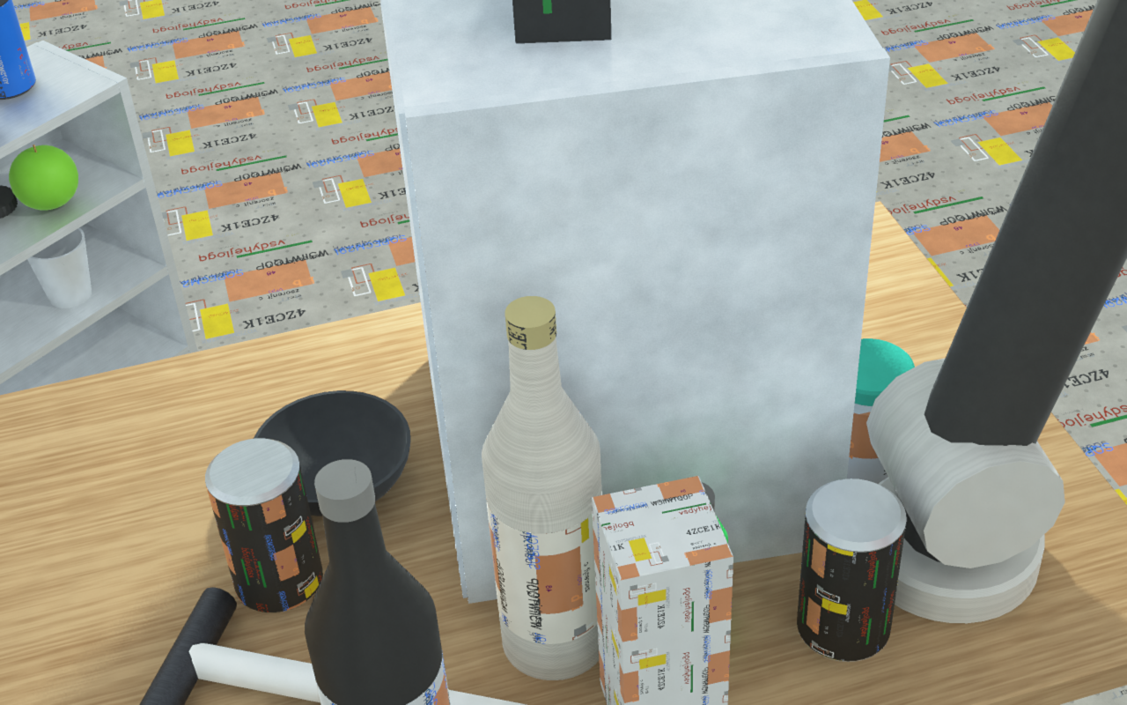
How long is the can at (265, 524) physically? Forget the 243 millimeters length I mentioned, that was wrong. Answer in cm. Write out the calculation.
Depth ≈ 111.9 cm
Endpoints: (244, 441), (286, 611)
Apparent span = √((286 - 244)² + (611 - 441)²) = 175 px
Focal length ≈ 1550 px
True span = depth × apparent span / focal length = 111.9 × 175 / 1550 = 12.6 cm
